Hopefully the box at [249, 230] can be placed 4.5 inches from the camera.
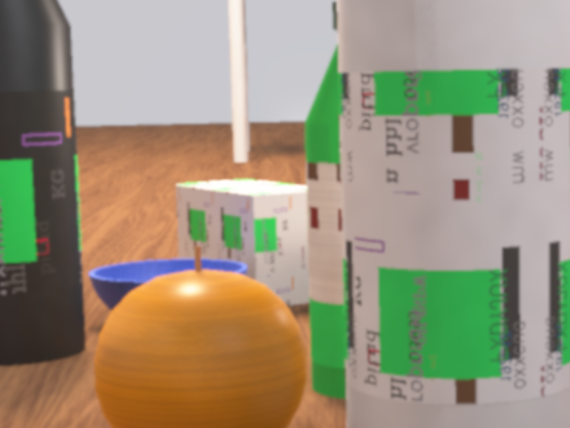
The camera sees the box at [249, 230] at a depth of 34.4 inches.
